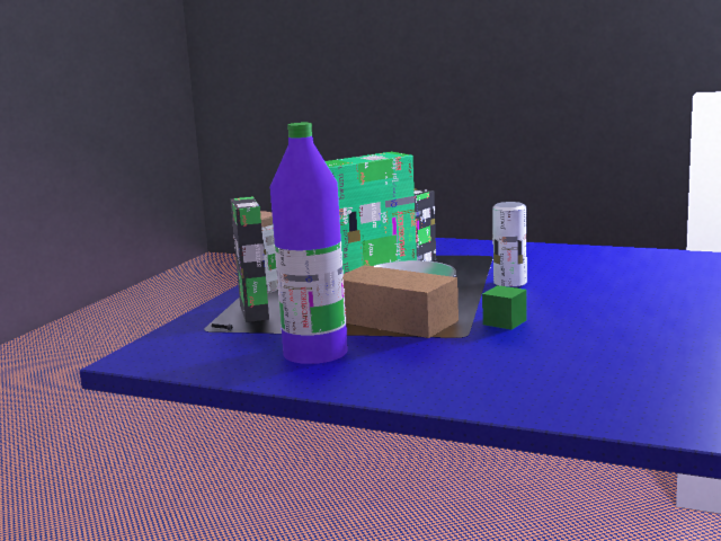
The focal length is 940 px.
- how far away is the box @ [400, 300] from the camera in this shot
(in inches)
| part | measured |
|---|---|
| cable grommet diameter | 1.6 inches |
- 52 inches
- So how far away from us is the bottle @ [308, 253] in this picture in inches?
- 47 inches
